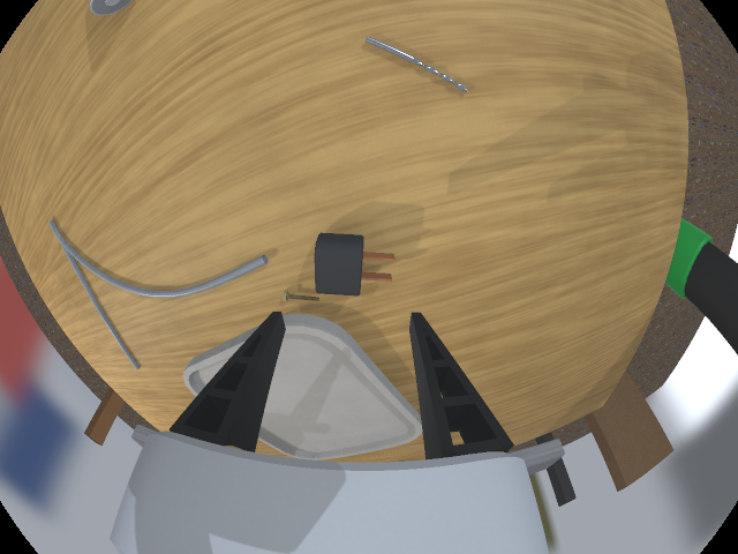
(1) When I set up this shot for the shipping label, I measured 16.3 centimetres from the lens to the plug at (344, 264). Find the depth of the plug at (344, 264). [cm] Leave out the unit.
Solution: 16.3
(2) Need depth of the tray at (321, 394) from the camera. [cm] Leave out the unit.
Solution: 27.3
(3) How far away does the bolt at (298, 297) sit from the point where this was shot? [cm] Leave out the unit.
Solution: 20.2
